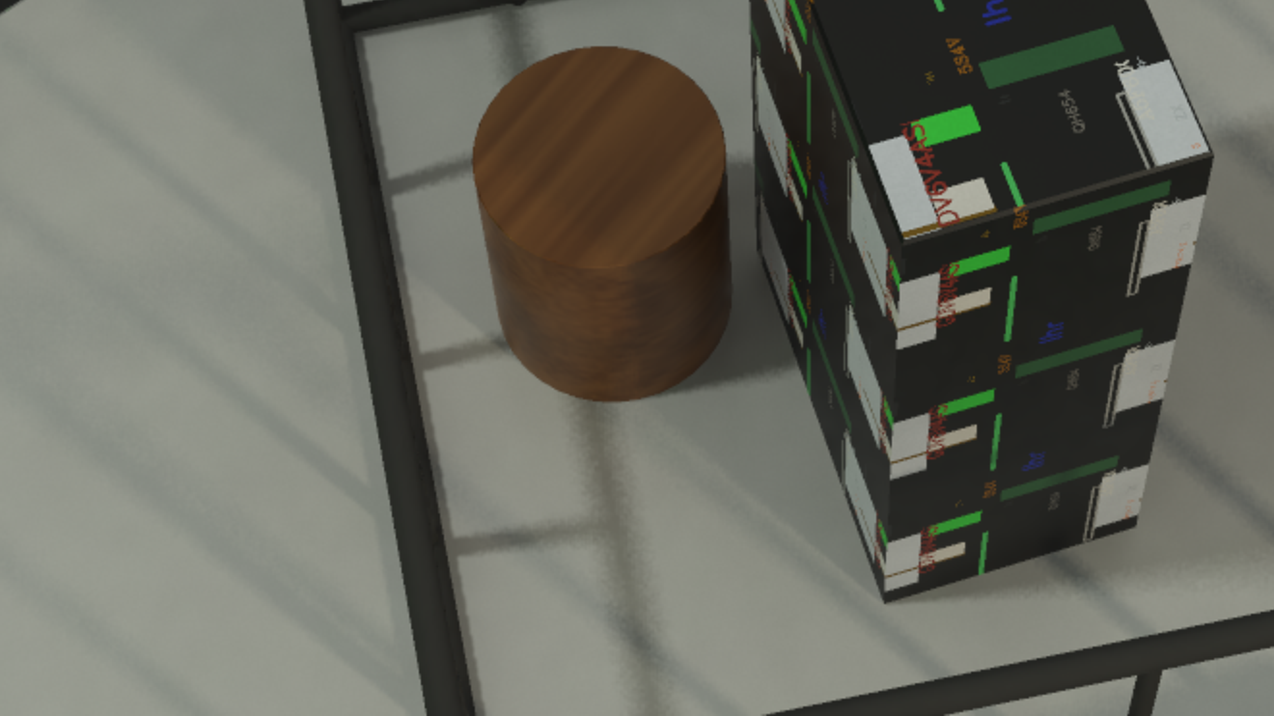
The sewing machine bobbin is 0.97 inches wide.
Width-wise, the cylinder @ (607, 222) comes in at 2.2 inches.
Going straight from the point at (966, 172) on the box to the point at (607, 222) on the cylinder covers 5.6 inches.
